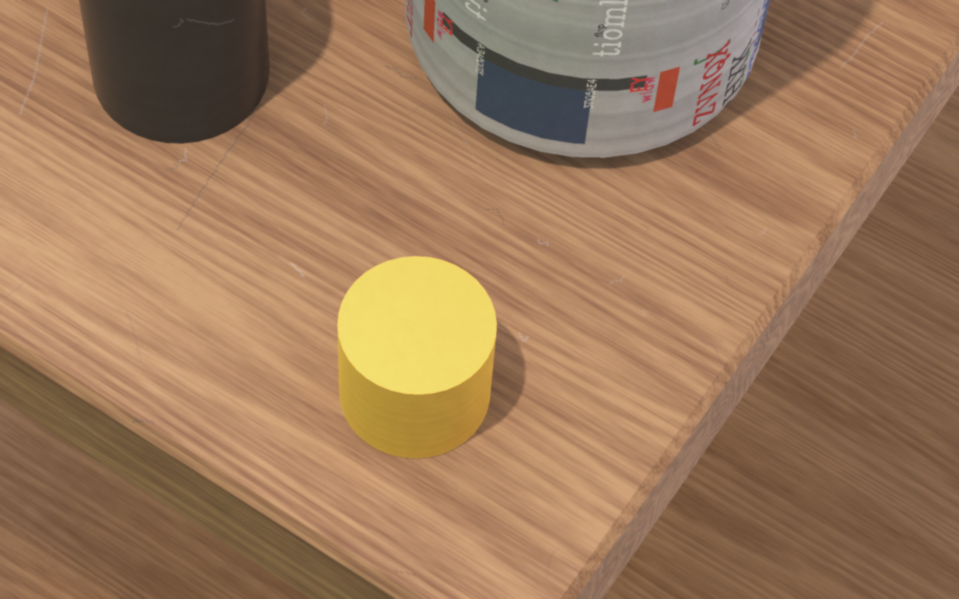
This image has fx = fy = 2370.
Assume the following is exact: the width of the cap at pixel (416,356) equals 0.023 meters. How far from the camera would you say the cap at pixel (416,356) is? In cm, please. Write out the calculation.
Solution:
Real span: about 2.3 cm (from the question)
Edges: (338, 357), (493, 357)
Span in the image = 493 - 338 = 155 px
Depth = focal length * real span / span in the image = 2370 * 2.3 / 155 = 35.2 cm
